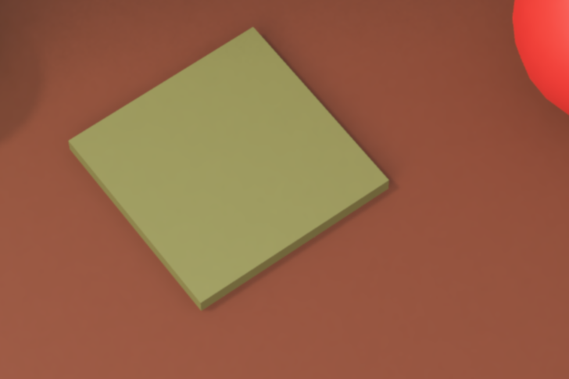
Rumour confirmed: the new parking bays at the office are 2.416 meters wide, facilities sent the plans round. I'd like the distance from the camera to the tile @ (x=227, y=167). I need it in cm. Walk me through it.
True size ≈ 7.9 cm
Edges: (133, 226), (320, 104)
Size in the image = √((320 − 133)² + (226 − 104)²) = 223 px
Focal length ≈ 2460 px
Distance from the camera = focal length × true size ÷ size in the image = 2460 × 7.9 ÷ 223 = 87.1 cm
